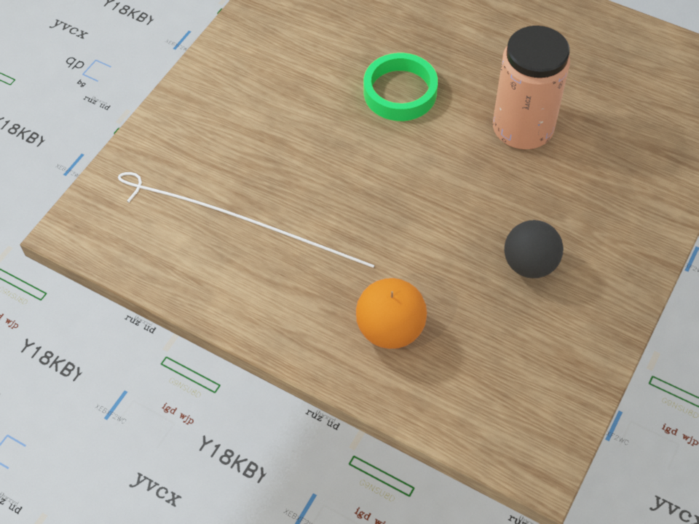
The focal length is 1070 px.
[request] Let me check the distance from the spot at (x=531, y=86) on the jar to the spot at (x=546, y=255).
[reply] It's about 0.2 m.
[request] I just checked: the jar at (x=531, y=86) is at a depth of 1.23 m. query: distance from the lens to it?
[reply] That's 1.23 m.
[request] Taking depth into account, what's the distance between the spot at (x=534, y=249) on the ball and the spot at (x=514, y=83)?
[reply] I get 0.202 m.
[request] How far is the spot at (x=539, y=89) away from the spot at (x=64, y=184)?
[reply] 1.234 m
